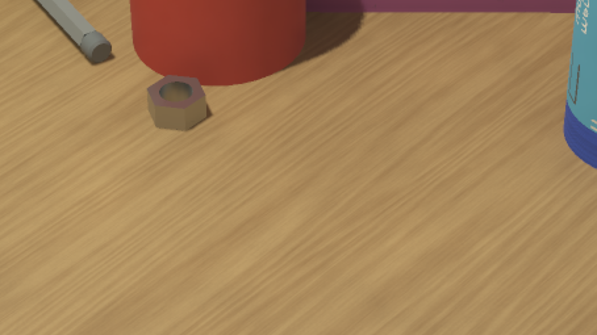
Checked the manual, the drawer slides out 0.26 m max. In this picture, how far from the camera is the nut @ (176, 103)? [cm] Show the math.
Real span ≈ 2.1 cm
Edge pixels: (147, 103), (205, 103)
Span in pixels = 205 - 147 = 58 px
Focal length ≈ 1800 px
Depth = focal length * real span / span in pixels = 1800 * 2.1 / 58 = 65.2 cm
